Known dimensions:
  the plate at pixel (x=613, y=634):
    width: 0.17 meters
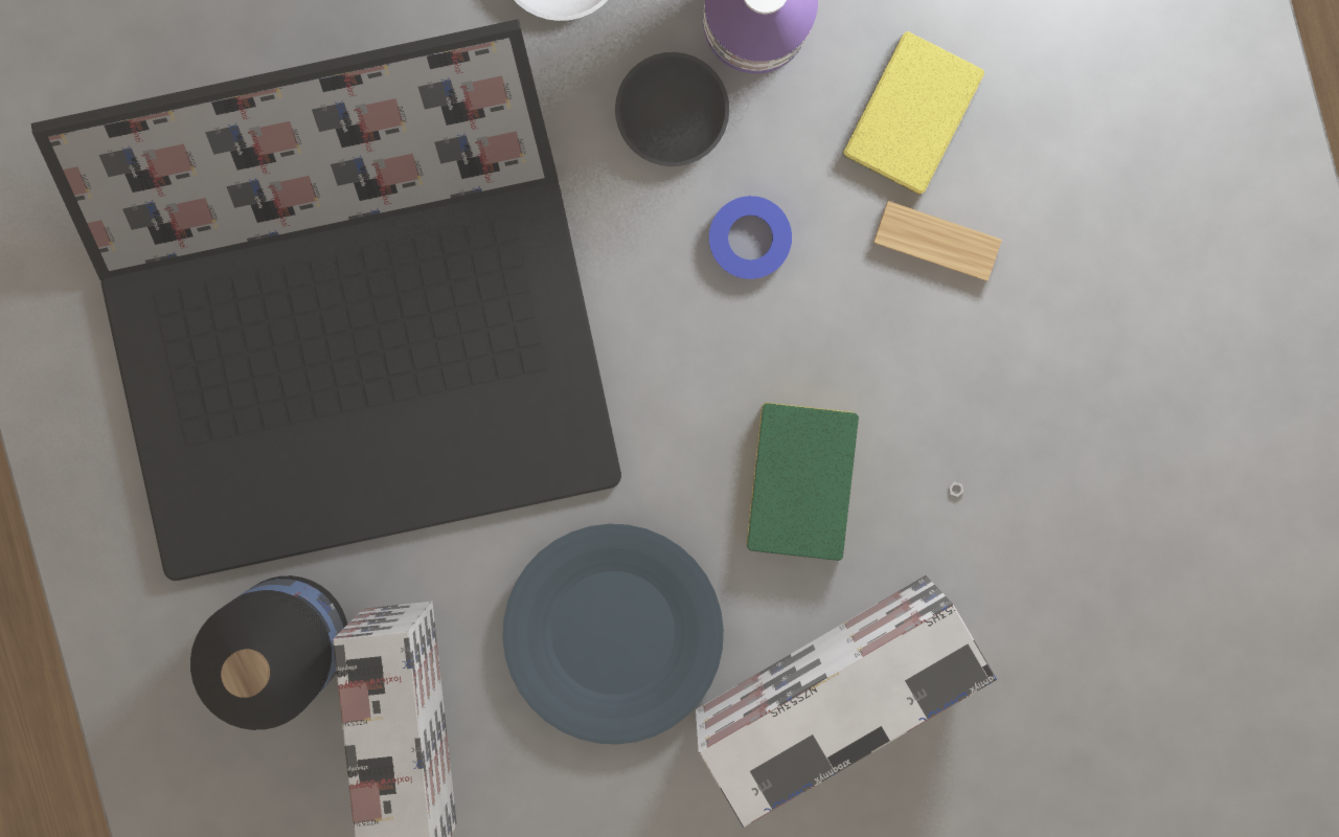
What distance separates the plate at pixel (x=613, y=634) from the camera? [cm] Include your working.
Physical size = 17.0 cm, as given
Opposite edges: (514, 683), (711, 585)
Apparent size = sqrt((711 - 514)^2 + (683 - 585)^2) = 220 px
Focal length: about 4210 px
Distance from the camera = focal length * physical size / apparent size = 4210 * 17.0 / 220 = 325.3 cm
